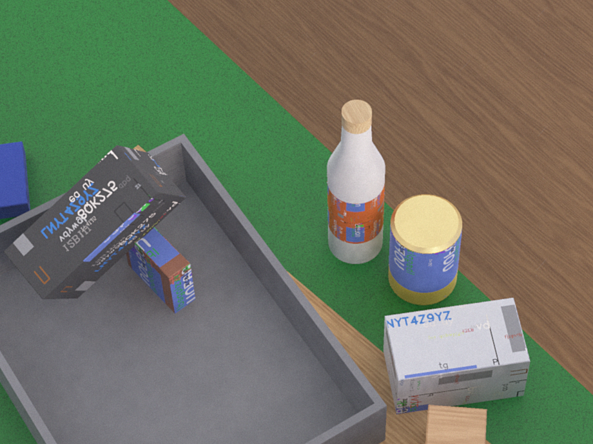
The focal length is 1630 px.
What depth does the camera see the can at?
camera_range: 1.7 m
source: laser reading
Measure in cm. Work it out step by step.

Distance from the camera ≈ 170.0 cm, as given
So the depth is 170.0 cm.
